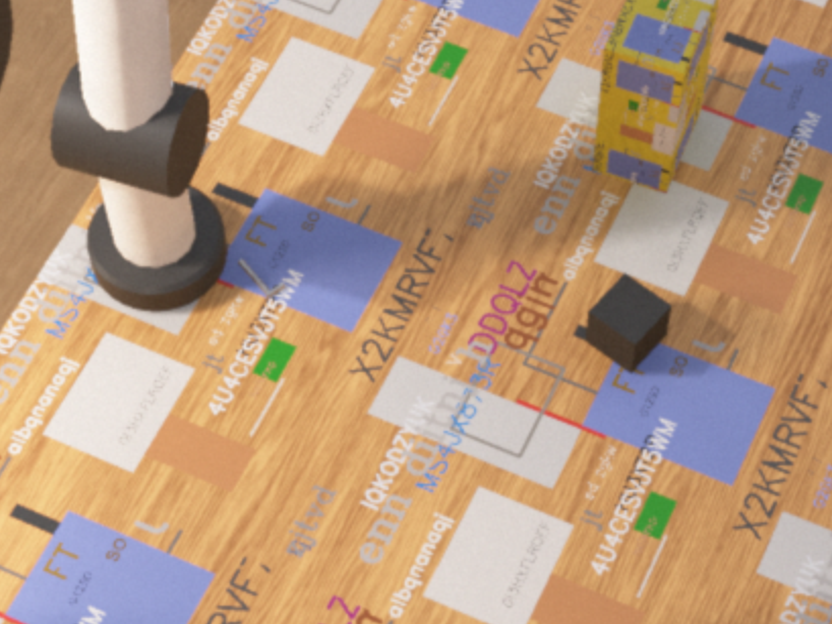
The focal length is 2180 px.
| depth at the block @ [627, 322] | 1.7 m |
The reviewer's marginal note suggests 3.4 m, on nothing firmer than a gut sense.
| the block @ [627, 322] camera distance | 1.7 m |
